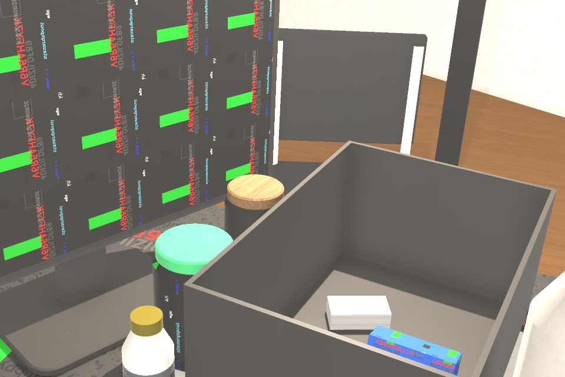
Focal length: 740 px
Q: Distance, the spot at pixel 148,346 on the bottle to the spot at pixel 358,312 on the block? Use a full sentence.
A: In the real scene, the spot at pixel 148,346 on the bottle and the spot at pixel 358,312 on the block are separated by 28.5 centimeters, point to point.
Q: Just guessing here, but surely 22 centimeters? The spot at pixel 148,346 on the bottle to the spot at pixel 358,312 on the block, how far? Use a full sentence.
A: As the crow flies, the spot at pixel 148,346 on the bottle to the spot at pixel 358,312 on the block is 28.5 centimeters.
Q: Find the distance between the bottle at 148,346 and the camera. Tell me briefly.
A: The bottle at 148,346 sits 68.2 centimeters from the camera.
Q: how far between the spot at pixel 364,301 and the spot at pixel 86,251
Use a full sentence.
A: The distance from the spot at pixel 364,301 to the spot at pixel 86,251 is 33.3 centimeters.
